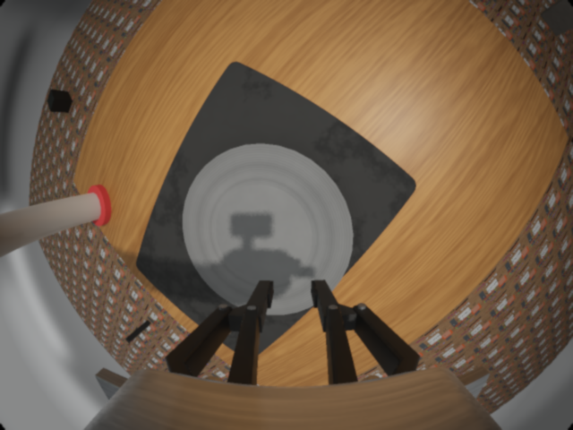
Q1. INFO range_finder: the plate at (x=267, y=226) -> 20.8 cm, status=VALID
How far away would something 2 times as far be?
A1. 41.6 cm

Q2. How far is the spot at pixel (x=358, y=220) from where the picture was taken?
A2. 19.2 cm

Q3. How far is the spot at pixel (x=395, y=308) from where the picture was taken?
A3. 20.2 cm

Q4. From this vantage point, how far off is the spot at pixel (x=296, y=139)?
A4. 18.8 cm

